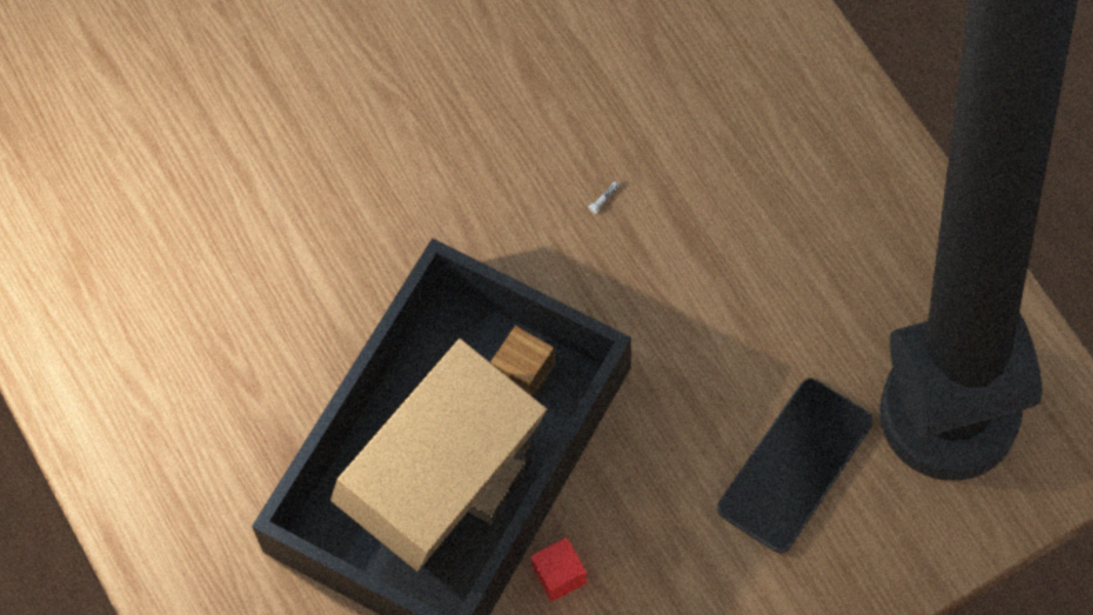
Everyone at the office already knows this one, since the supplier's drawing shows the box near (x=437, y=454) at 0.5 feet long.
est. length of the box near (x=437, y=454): 0.5 feet
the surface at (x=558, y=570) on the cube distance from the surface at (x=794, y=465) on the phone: 0.7 feet
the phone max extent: 0.4 feet
